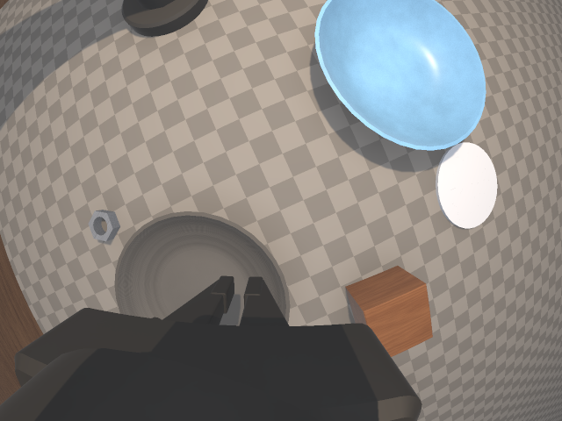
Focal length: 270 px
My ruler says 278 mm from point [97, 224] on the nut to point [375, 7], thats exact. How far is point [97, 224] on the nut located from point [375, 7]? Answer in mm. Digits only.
278
